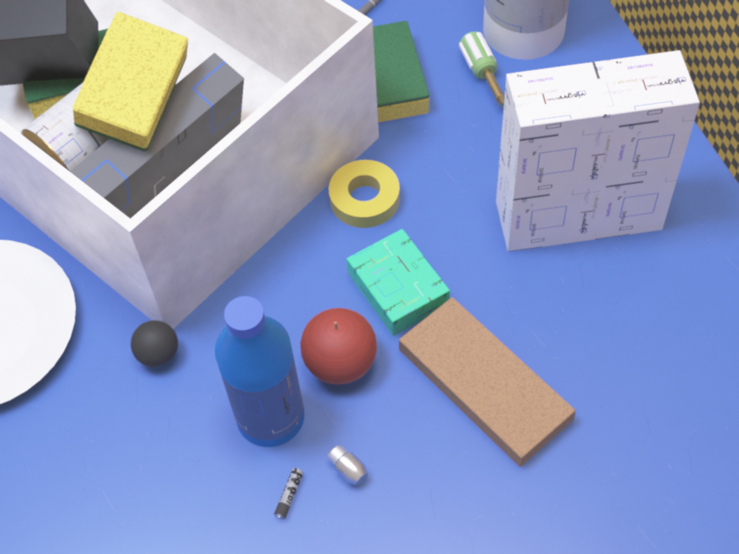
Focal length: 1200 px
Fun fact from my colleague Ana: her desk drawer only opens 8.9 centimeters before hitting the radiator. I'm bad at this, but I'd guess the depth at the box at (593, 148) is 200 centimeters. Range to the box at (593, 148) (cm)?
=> About 103.1 centimeters.
